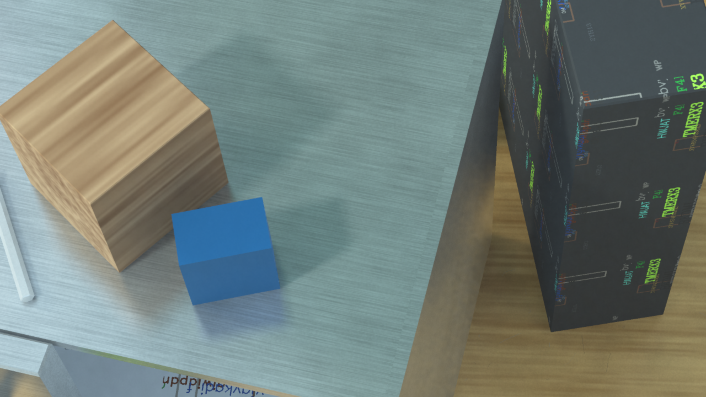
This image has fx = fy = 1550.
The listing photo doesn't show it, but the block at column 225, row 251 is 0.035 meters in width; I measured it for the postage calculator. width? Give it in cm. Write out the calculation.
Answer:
Real size = 3.5 cm (as stated)
Answer: 3.5 cm
